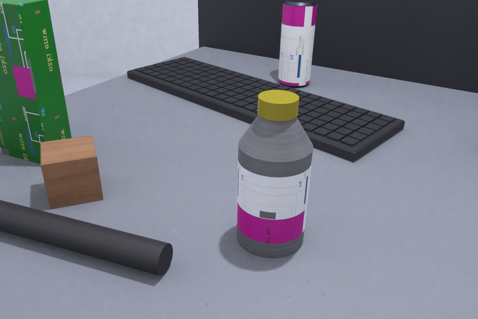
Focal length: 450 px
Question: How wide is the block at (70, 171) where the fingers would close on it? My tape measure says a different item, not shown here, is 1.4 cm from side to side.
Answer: 4.8 cm.

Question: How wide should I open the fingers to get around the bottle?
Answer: 5.5 cm.

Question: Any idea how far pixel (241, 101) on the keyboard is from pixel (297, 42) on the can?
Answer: 14.9 cm.

